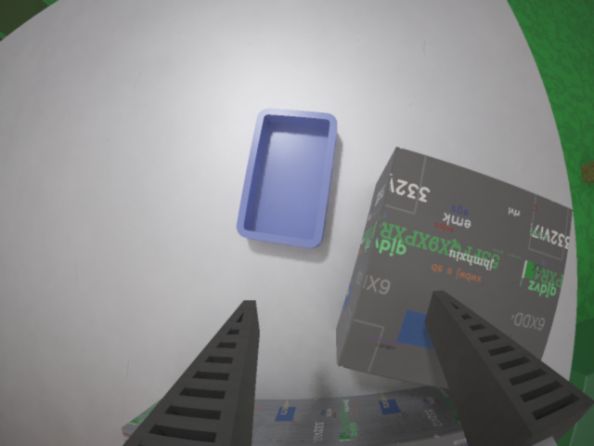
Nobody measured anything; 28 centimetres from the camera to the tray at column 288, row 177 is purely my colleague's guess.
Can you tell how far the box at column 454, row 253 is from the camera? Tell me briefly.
Around 12.6 centimetres.
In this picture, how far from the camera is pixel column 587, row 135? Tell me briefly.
101.7 centimetres.
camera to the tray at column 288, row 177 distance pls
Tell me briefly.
Looks like 21.4 centimetres.
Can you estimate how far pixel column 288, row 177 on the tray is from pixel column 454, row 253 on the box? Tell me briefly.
My estimate is 12.6 centimetres.
